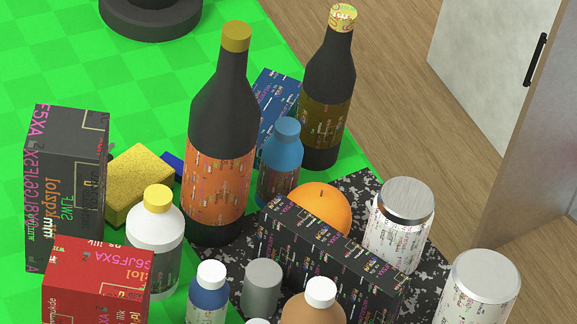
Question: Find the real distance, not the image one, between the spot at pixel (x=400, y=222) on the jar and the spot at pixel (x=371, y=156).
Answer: 4.8 feet

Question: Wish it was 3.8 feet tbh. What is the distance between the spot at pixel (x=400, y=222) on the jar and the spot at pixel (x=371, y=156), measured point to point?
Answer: 4.8 feet

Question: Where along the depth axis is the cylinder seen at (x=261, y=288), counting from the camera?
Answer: 4.6 feet

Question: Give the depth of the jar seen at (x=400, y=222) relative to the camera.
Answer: 4.7 feet

